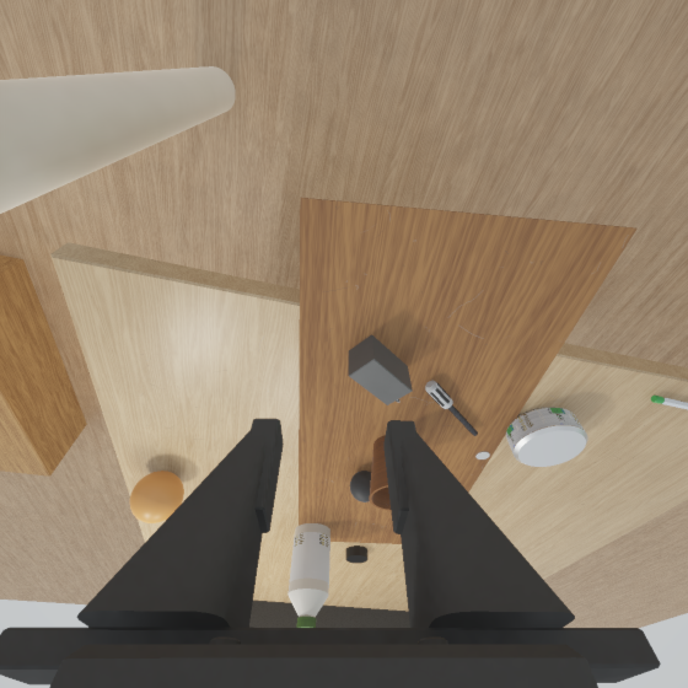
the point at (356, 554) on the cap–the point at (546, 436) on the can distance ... 18.5 in
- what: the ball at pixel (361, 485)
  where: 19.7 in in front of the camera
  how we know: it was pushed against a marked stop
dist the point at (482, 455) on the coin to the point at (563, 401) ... 5.3 in
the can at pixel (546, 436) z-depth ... 16.4 in
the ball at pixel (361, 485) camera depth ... 19.7 in
